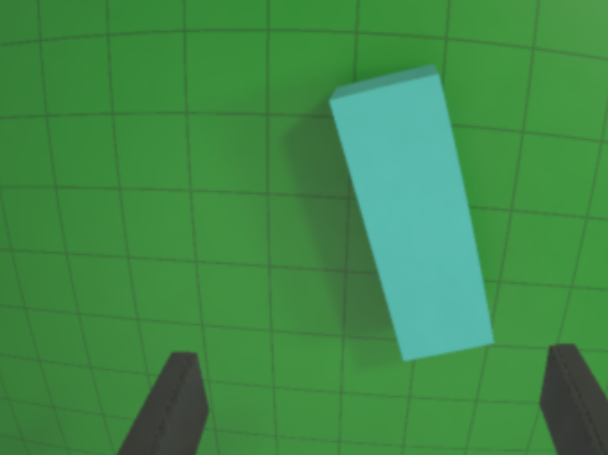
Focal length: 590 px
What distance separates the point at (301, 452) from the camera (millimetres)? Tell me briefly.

325 millimetres from the camera.

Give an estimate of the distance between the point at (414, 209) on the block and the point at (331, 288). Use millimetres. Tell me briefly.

Around 70 millimetres.

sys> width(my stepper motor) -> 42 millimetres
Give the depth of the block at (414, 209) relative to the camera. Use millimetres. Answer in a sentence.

It's roughly 227 millimetres from the lens.

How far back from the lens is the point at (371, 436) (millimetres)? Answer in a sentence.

The point at (371, 436) sits about 313 millimetres away.

